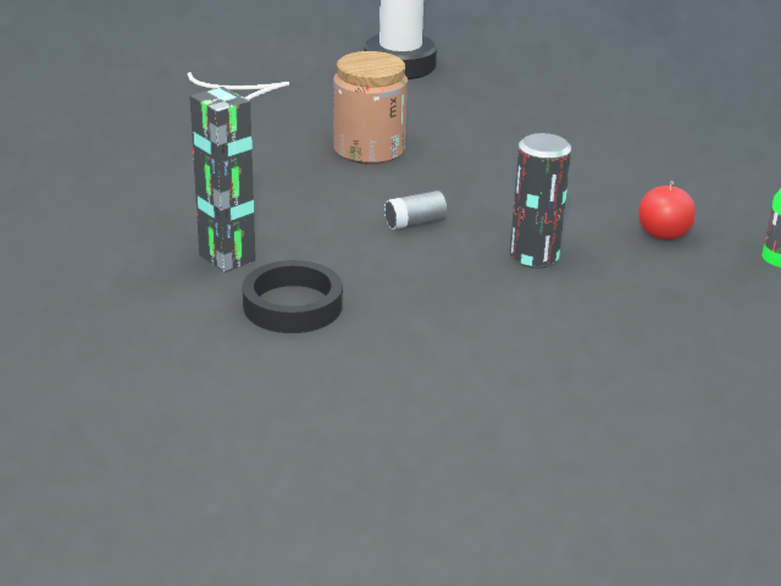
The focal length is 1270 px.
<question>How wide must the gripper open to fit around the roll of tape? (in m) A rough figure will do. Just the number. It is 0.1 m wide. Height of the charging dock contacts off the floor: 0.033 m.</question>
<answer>0.1</answer>
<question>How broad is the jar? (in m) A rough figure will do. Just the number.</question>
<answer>0.1</answer>
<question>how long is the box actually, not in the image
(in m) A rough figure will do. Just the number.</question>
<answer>0.2</answer>
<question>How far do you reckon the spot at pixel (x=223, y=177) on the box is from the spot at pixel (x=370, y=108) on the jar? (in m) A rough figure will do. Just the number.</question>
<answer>0.3</answer>
